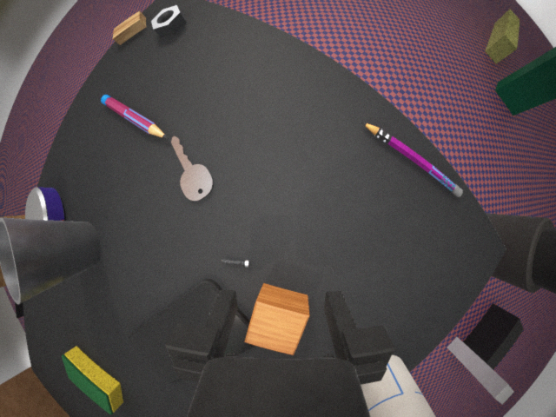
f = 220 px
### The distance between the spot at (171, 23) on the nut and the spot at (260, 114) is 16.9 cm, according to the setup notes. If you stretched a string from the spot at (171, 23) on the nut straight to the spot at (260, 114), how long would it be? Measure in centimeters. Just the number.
16.9

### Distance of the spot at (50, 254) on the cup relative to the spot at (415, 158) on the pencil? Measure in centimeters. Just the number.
34.2

